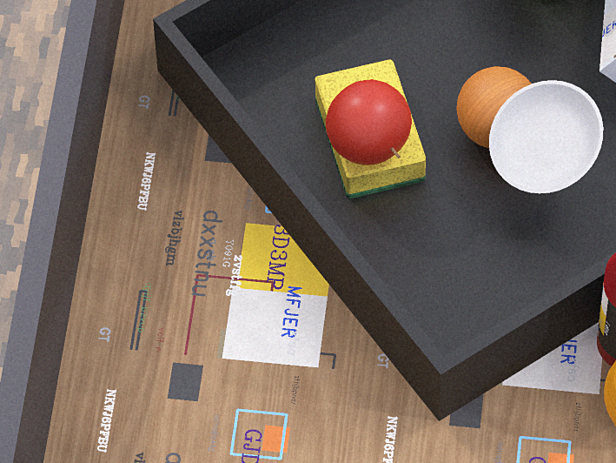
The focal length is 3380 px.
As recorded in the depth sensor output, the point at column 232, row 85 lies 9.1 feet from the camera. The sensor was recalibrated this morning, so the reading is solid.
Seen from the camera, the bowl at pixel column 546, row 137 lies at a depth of 8.8 feet.
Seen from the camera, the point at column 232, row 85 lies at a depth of 9.1 feet.
